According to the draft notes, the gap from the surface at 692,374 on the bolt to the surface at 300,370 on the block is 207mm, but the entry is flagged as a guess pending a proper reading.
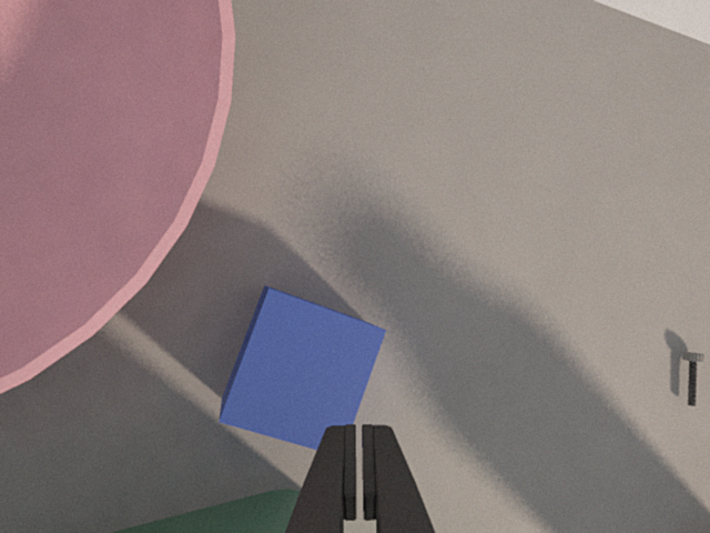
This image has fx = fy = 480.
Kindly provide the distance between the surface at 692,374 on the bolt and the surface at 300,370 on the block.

About 160mm.

